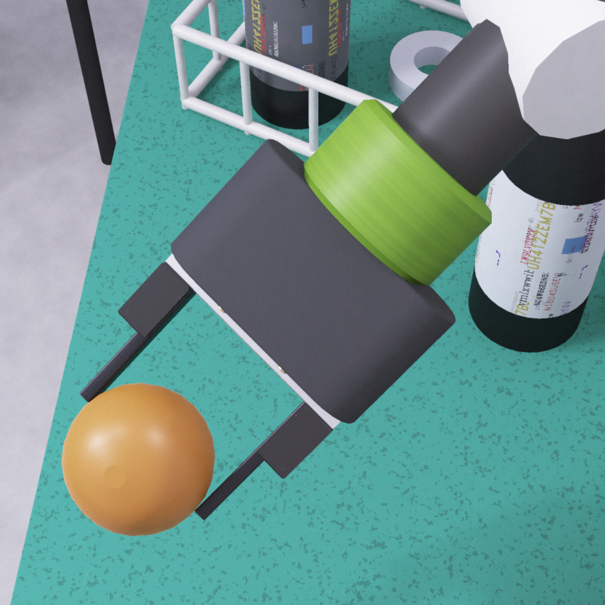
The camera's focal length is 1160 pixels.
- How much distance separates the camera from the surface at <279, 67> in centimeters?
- 80.1 cm
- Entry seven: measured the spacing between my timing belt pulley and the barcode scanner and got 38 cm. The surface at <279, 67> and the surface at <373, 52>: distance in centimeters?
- 14.8 cm
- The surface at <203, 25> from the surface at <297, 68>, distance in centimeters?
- 17.7 cm
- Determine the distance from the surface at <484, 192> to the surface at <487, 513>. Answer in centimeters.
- 25.2 cm
